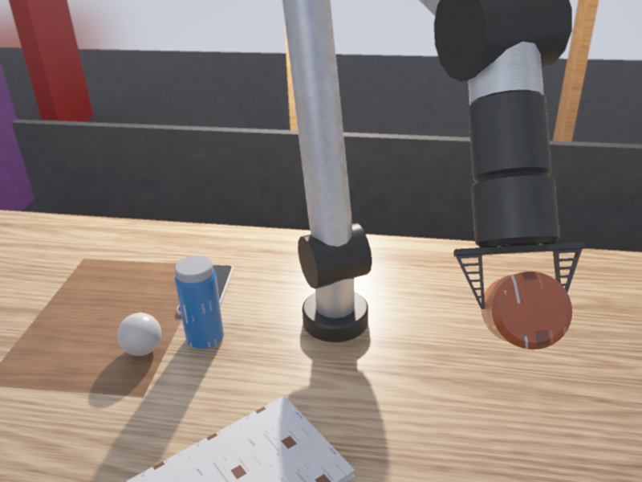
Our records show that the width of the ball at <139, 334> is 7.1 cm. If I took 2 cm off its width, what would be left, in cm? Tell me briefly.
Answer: It works out to 5.1 cm.
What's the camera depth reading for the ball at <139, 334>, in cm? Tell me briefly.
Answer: The depth is 105.8 cm.
